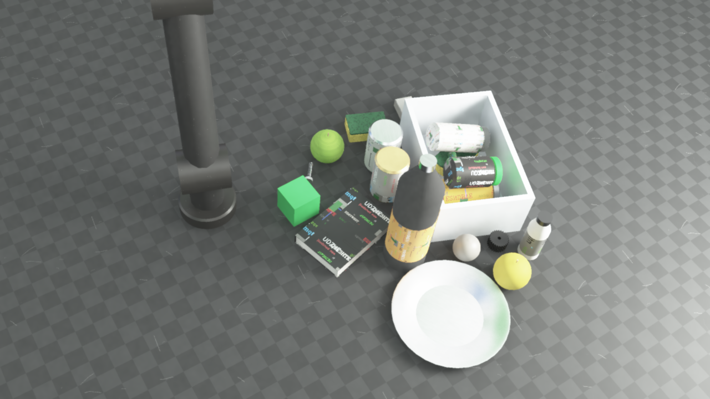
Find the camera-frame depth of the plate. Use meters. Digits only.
1.5
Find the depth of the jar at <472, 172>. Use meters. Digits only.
1.54
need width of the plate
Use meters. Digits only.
0.23
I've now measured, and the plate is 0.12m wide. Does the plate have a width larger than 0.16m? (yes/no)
no
